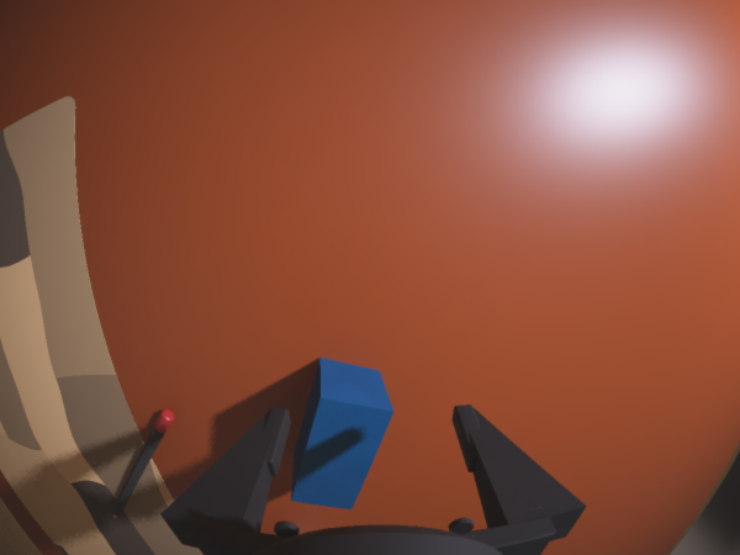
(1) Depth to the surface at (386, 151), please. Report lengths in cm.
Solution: 15.2cm
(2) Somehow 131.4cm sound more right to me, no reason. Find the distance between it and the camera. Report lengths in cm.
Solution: 15.2cm
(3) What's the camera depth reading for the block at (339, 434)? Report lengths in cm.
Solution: 13.8cm
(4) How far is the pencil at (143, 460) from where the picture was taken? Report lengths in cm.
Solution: 16.2cm
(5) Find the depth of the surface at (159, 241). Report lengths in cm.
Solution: 14.6cm
